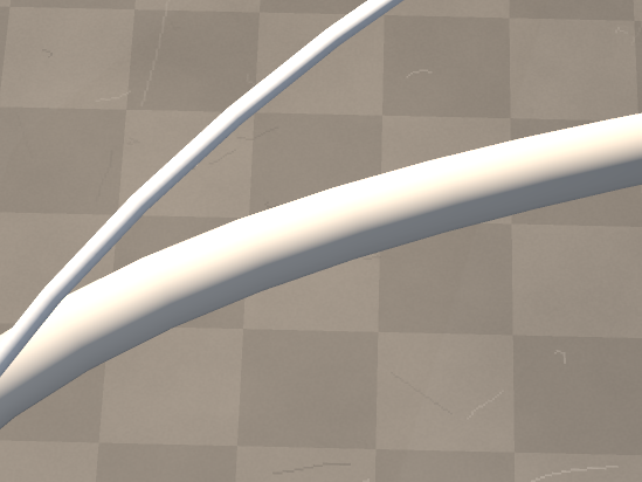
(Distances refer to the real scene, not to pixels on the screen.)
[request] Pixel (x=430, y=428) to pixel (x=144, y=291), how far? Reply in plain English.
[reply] Taking depth into account, pixel (x=430, y=428) and pixel (x=144, y=291) are 22.1 cm apart.
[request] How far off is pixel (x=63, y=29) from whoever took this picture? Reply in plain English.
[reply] The depth of pixel (x=63, y=29) is 76.4 cm.
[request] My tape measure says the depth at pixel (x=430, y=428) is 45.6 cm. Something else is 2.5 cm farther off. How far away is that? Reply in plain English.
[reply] That comes to 48.1 cm.
